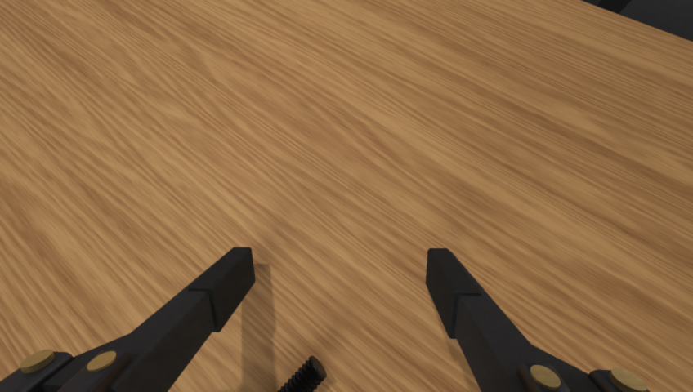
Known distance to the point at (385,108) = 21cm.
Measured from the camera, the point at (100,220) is 17.8cm away.
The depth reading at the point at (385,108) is 21cm.
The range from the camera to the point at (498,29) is 24.2cm.
